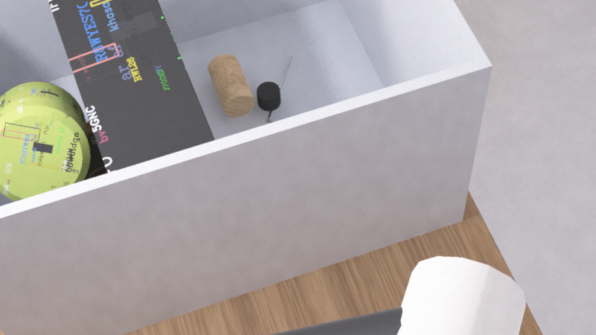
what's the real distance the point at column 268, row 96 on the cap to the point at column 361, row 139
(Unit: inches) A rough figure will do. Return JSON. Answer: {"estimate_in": 9}
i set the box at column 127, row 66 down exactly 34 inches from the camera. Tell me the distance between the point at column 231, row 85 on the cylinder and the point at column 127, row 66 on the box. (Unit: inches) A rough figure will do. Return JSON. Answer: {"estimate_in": 8}
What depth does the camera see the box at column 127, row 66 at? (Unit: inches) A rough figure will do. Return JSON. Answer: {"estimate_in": 34}
